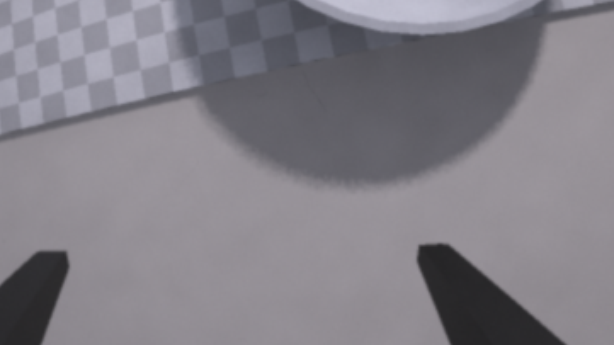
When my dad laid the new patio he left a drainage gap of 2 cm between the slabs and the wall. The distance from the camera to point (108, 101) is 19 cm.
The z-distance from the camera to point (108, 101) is 19 cm.
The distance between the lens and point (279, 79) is 18.2 cm.
